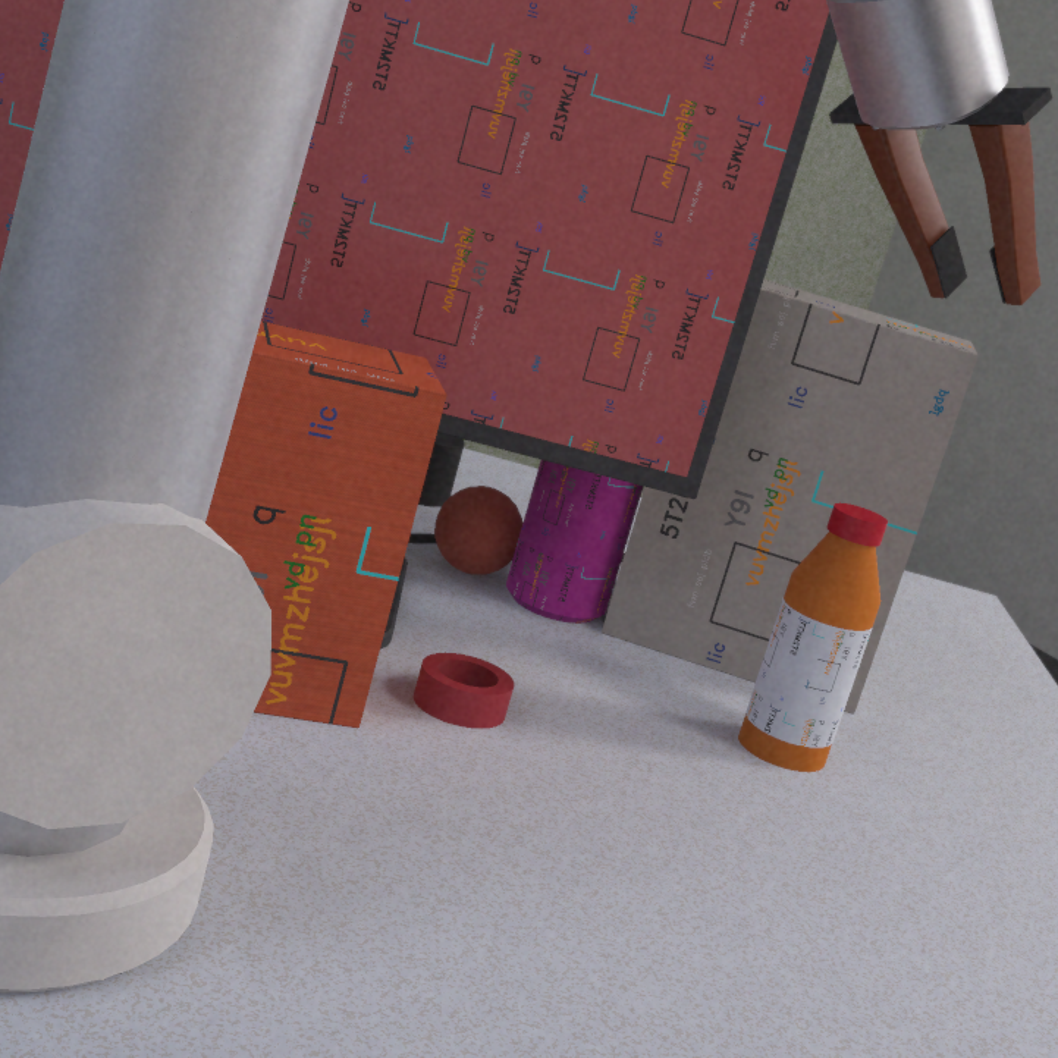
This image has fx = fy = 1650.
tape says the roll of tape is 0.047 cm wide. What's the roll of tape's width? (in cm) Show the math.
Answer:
0.047 cm can't be right, so I'll go by the picture.
Depth ≈ 83.0 cm
Edges: (419, 679), (508, 702)
Apparent span = sqrt((508 - 419)^2 + (702 - 679)^2) = 92 px
Actual span = depth * apparent span / focal length = 83.0 * 92 / 1650 = 4.6 cm
